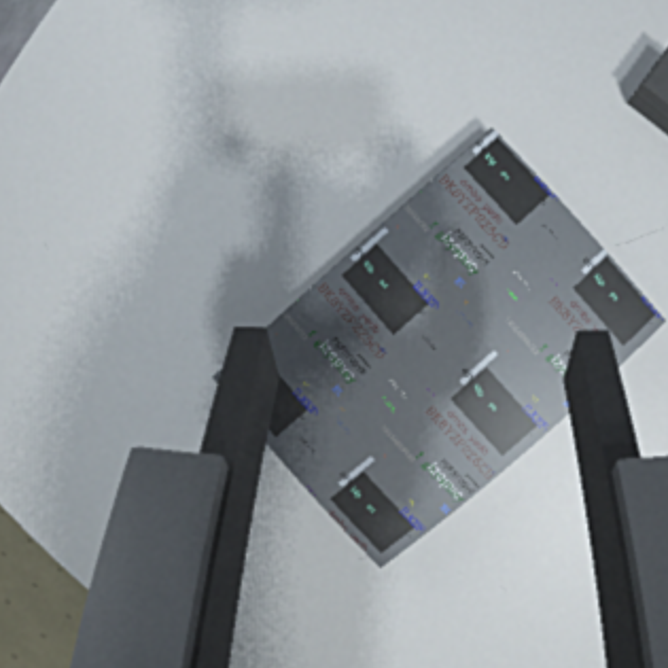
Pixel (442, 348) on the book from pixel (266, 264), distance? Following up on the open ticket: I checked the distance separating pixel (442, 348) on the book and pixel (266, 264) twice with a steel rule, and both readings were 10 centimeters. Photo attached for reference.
10 centimeters
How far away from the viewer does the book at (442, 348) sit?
26 centimeters
